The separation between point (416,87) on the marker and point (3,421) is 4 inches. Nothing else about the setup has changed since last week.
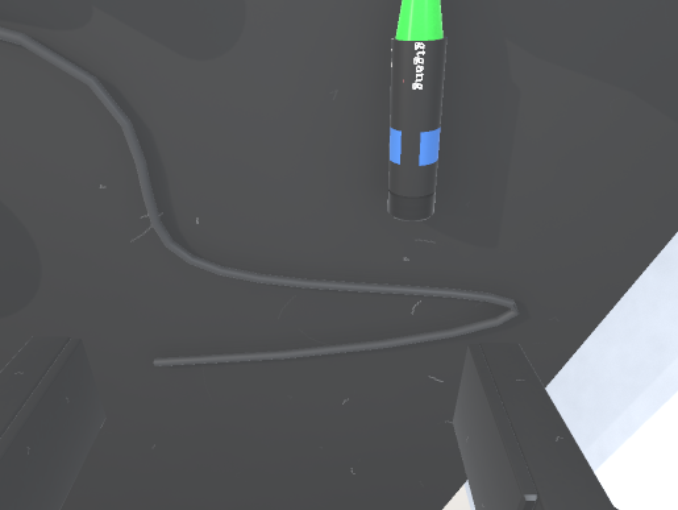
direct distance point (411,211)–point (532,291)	2.3 inches
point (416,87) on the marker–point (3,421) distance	4 inches
